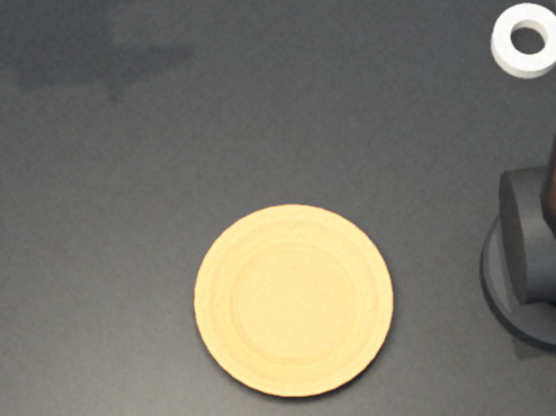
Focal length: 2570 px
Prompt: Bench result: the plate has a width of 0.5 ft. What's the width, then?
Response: 0.5 ft

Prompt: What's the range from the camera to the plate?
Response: 6.6 ft

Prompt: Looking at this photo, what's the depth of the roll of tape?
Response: 6.9 ft

